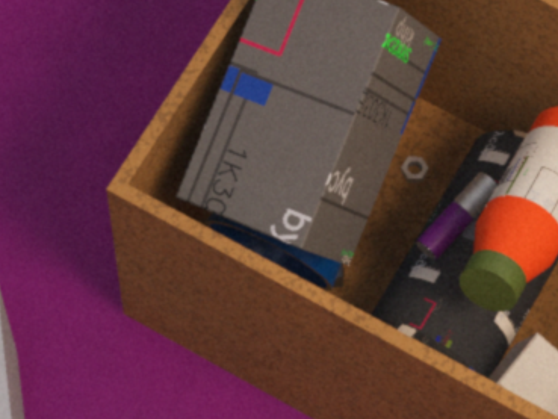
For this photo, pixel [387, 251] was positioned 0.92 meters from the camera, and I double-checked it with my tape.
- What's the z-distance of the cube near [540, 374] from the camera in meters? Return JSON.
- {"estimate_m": 0.85}
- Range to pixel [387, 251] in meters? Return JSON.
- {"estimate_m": 0.92}
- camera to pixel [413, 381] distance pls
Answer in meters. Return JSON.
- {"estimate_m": 0.8}
